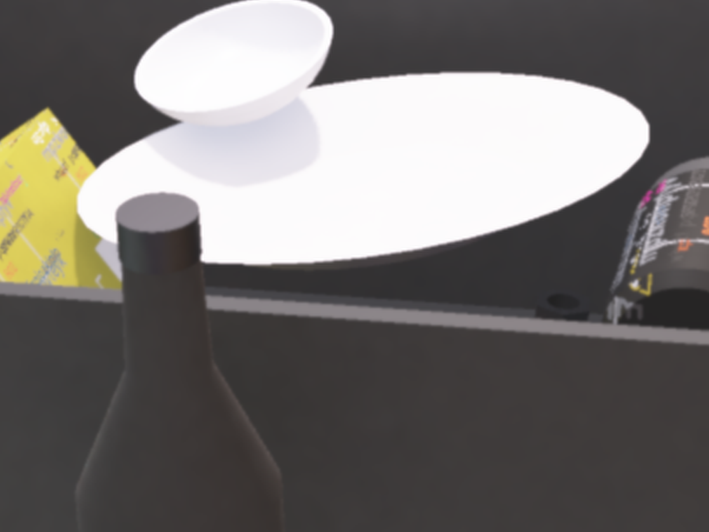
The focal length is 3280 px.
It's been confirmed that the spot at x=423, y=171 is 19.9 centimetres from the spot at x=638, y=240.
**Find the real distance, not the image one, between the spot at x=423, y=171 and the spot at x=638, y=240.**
19.9 centimetres

